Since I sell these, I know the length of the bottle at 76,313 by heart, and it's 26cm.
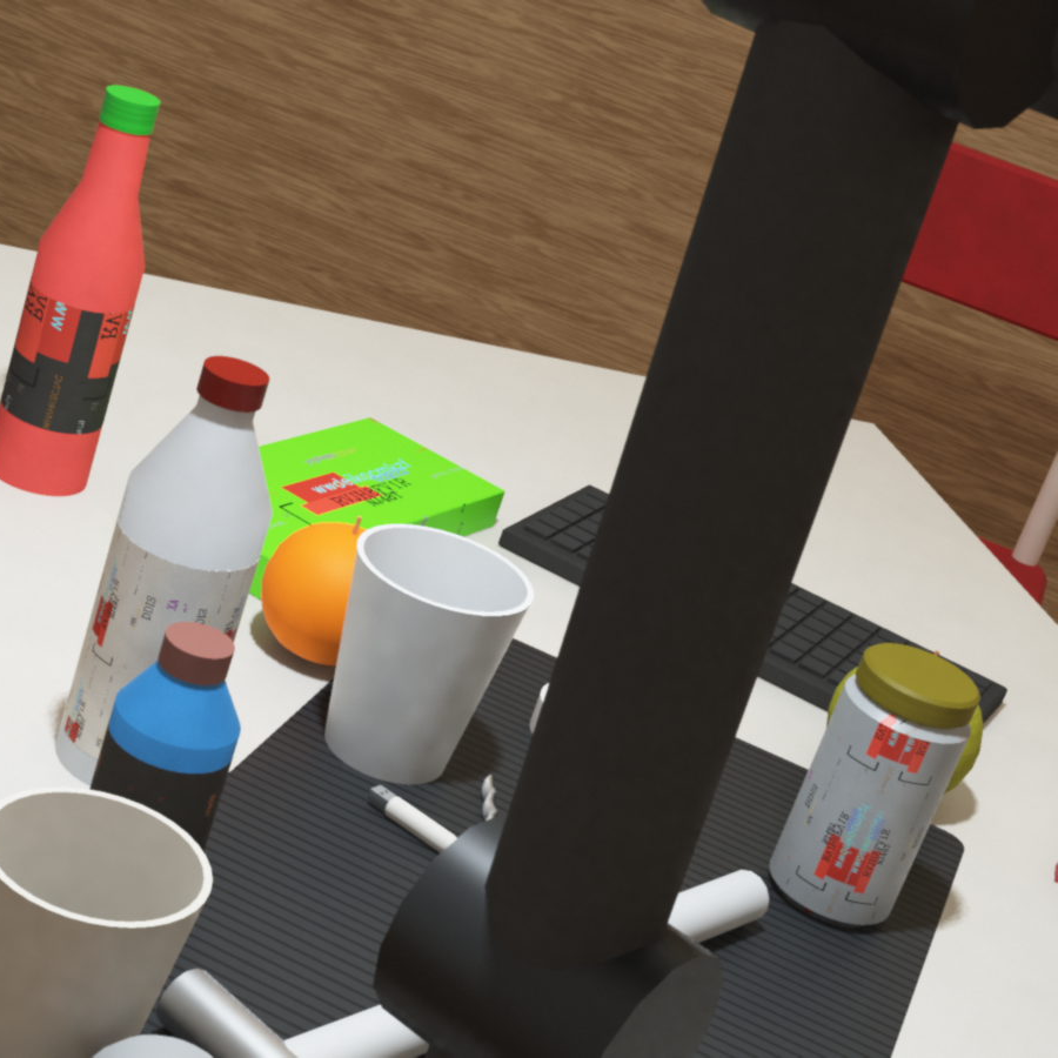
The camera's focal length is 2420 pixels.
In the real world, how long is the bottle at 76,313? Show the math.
Physical span ≈ 26.0 cm (as stated)
No estimate is needed, so the answer is 26.0 cm.
